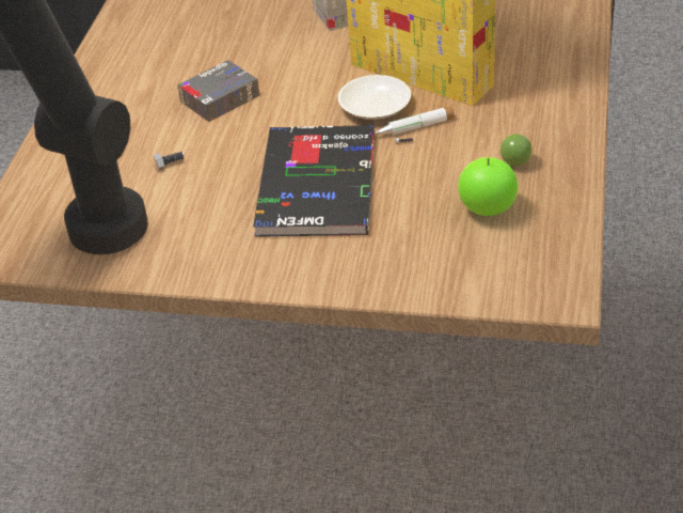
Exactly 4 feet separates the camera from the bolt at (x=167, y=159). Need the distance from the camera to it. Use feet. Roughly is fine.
4
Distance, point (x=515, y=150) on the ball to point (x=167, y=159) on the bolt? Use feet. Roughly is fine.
1
